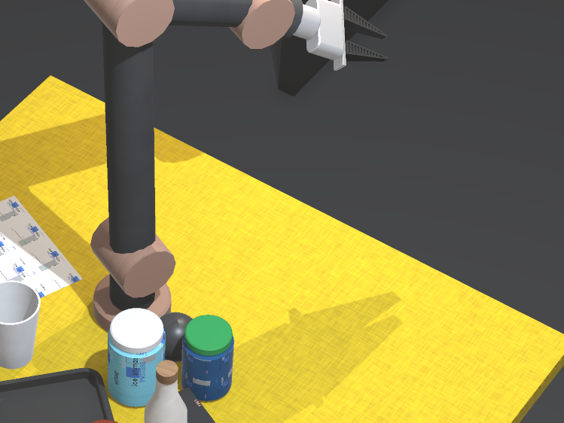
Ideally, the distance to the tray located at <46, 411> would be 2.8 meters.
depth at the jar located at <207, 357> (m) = 3.55
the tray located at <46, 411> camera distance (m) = 3.6
